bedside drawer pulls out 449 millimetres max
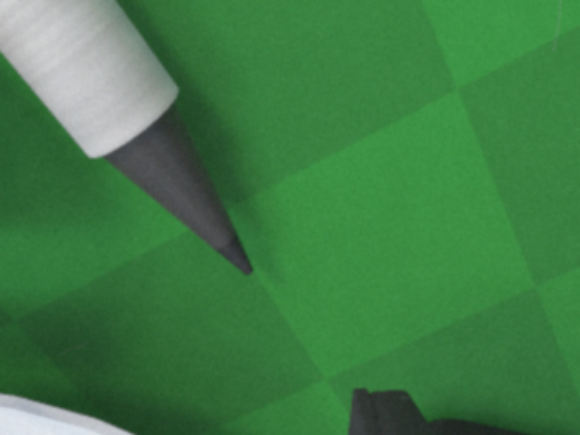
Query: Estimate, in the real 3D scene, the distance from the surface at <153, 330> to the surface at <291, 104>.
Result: I'd say 56 millimetres.
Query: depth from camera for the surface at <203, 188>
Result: I'd estimate 103 millimetres.
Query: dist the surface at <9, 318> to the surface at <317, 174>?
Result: It comes to 70 millimetres.
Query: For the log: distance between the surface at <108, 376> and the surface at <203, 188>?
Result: 58 millimetres
